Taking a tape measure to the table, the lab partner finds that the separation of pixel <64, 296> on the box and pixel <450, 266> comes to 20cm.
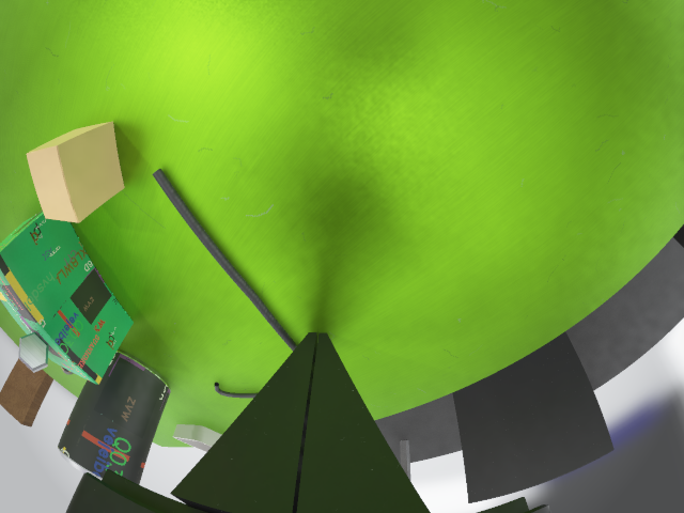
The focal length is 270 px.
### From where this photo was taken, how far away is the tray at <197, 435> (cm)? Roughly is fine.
29

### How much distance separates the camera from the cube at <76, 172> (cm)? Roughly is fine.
6

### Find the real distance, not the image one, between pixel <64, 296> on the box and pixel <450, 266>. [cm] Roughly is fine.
20

